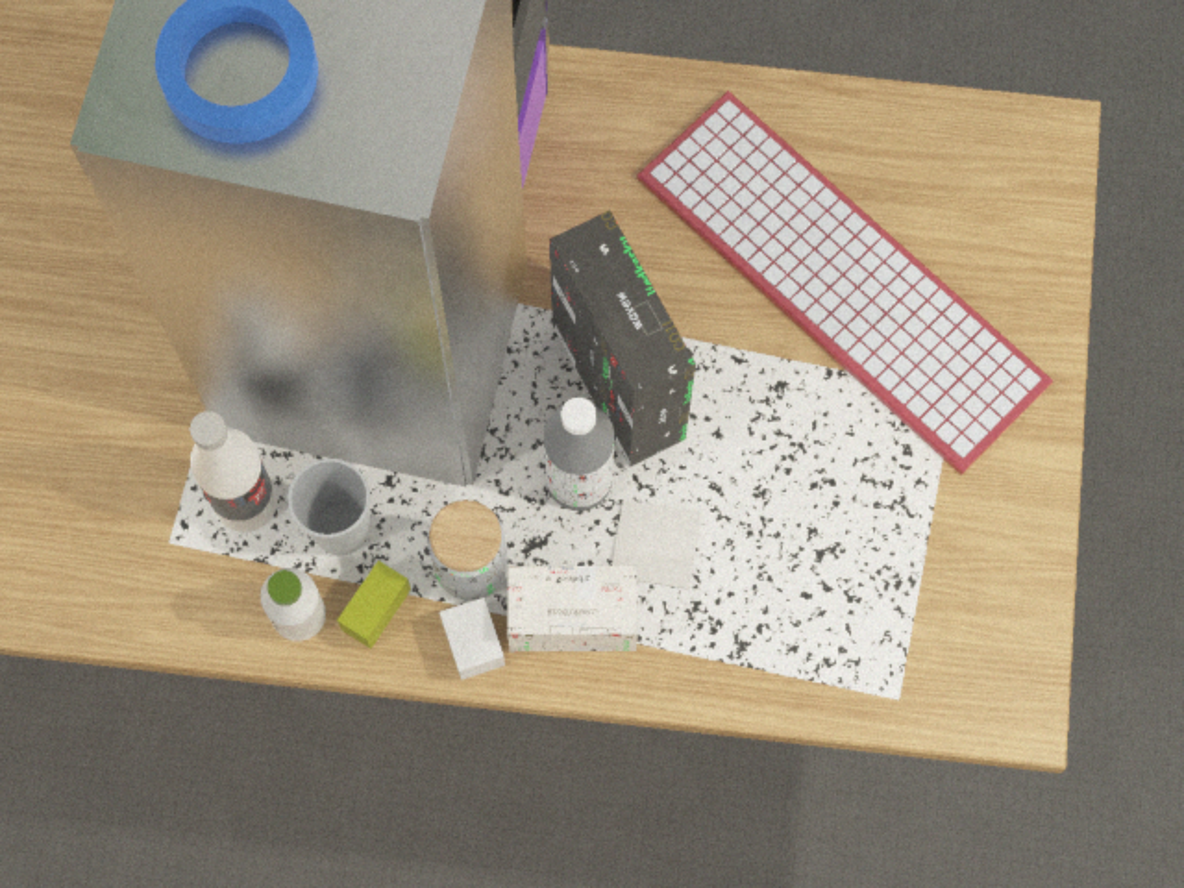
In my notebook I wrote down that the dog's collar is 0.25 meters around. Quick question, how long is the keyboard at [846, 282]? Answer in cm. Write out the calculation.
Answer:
Depth ≈ 224.6 cm
Edges: (683, 132), (1007, 428)
Span in pixels = √((1007 − 683)² + (428 − 132)²) = 439 px
Focal length ≈ 2310 px
Real span = depth × span in pixels / focal length = 224.6 × 439 / 2310 = 42.7 cm
